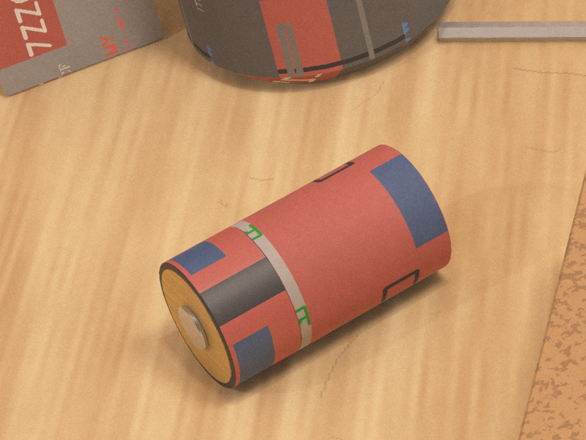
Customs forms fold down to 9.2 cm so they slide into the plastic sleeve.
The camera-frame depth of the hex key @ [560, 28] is 66 cm.
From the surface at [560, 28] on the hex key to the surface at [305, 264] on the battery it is 13.2 cm.
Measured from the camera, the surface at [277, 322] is 56.3 cm away.
